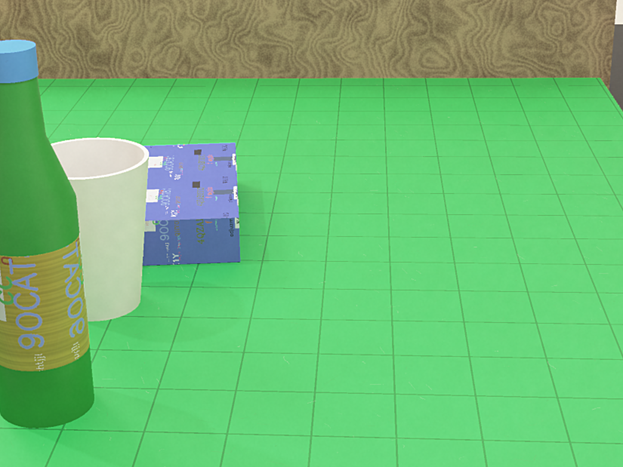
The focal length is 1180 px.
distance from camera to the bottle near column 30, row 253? 67.4 cm.
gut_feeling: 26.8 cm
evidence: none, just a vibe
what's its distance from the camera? 67.4 cm.
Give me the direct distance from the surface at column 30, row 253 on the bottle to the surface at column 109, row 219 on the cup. 14.3 cm.
